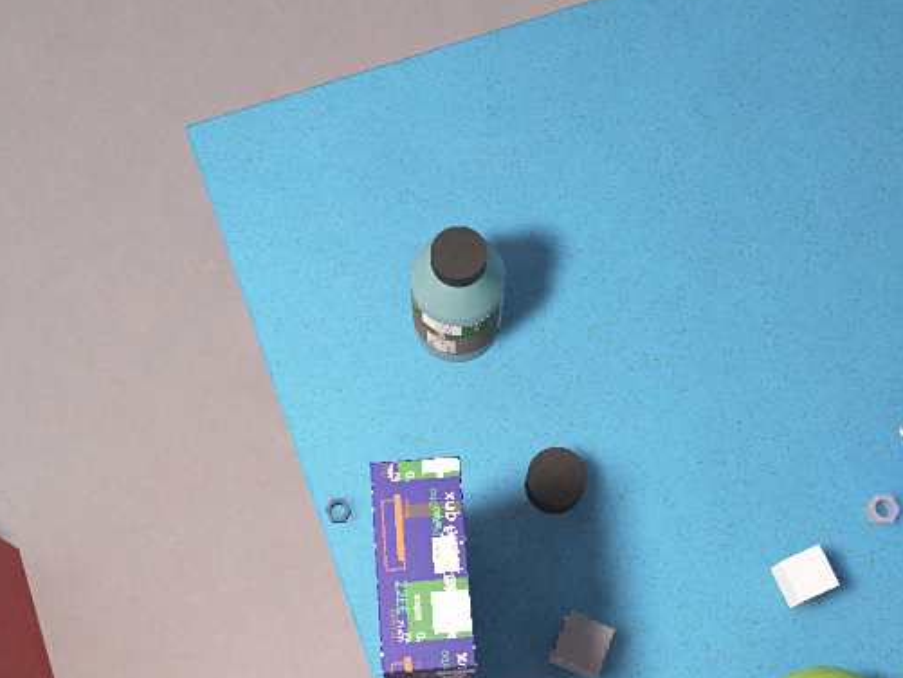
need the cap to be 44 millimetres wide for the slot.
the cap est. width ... 35 millimetres
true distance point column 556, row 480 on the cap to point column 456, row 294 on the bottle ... 123 millimetres
